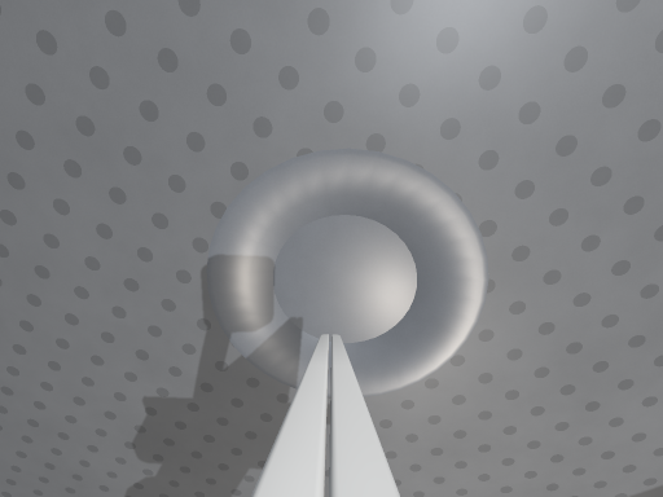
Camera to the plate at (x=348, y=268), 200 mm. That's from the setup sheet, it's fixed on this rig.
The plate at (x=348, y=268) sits 200 mm from the camera.
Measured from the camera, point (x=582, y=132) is 165 mm away.
